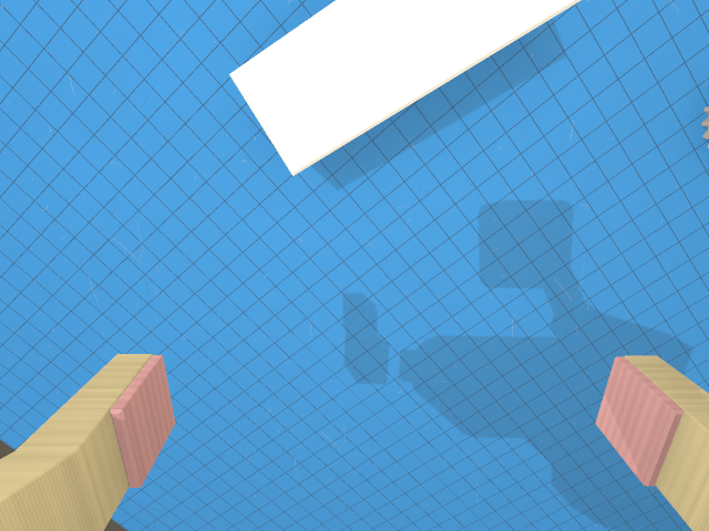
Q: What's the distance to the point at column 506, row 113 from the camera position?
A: 18.2 centimetres
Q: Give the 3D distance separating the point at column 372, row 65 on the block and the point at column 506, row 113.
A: 7.6 centimetres
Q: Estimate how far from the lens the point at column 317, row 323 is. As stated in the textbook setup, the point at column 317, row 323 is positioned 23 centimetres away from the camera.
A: 23 centimetres
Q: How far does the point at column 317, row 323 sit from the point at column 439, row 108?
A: 12.9 centimetres
